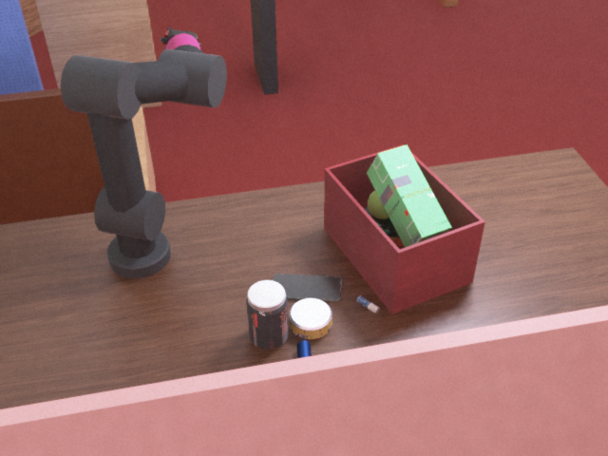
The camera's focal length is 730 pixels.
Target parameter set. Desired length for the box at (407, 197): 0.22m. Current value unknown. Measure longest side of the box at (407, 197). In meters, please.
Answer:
0.2m
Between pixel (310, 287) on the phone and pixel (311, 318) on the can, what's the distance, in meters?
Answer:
0.12m
